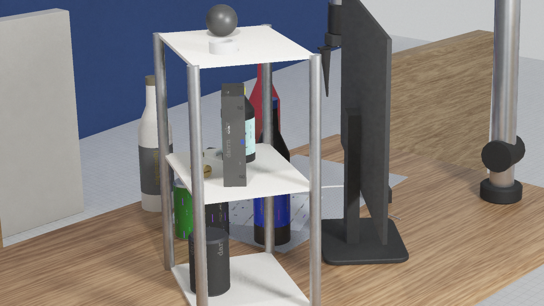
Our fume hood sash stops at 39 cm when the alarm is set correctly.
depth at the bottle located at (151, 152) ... 223 cm
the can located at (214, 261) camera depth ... 184 cm
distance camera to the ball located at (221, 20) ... 178 cm
